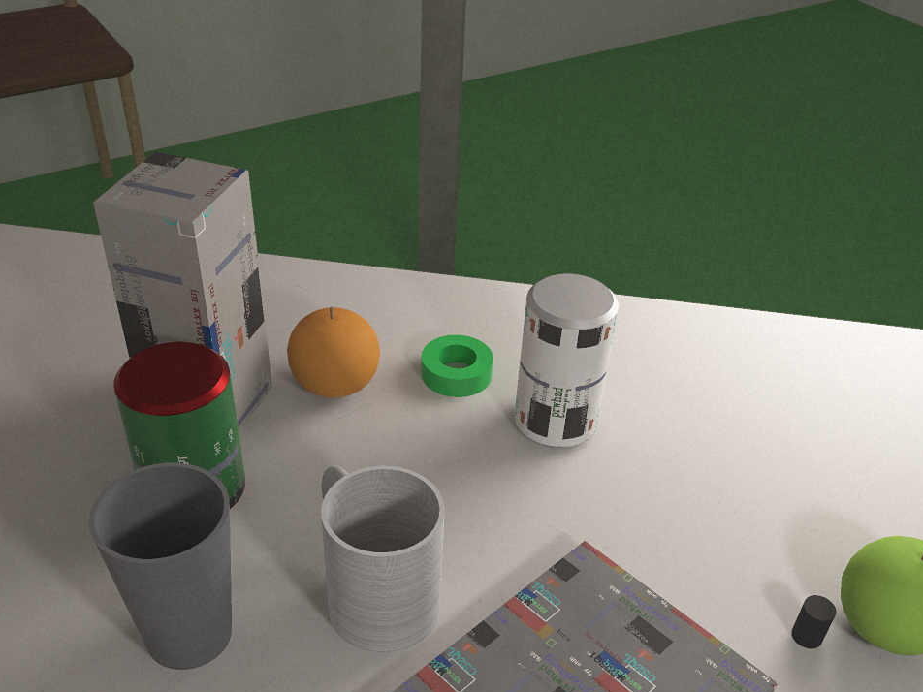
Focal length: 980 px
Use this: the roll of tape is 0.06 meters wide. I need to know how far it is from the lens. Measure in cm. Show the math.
Actual span = 6.0 cm (your figure)
Opposite edges: (421, 363), (491, 368)
Span in pixels = sqrt((491 - 421)^2 + (368 - 363)^2) = 70 px
Depth = focal length * actual span / span in pixels = 980 * 6.0 / 70 = 84.0 cm
